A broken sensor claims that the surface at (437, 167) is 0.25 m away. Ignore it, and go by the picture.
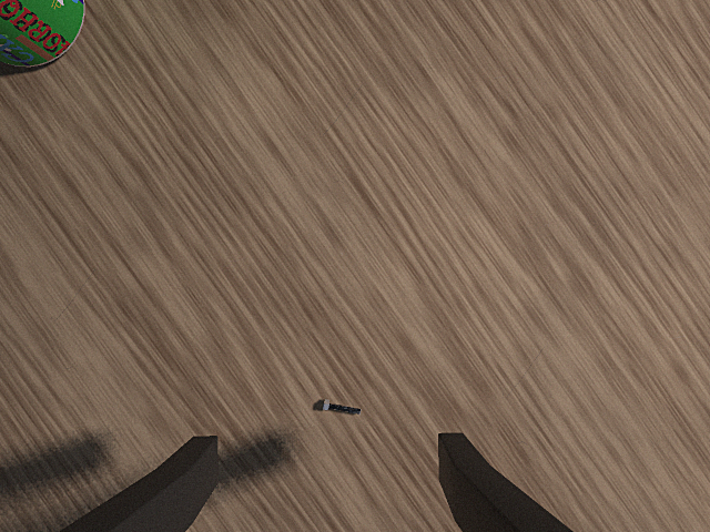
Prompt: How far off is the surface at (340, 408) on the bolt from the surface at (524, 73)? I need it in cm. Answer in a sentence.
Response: As the crow flies, the surface at (340, 408) on the bolt to the surface at (524, 73) is 18 cm.

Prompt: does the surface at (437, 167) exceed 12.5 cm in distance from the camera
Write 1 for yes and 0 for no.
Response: 1

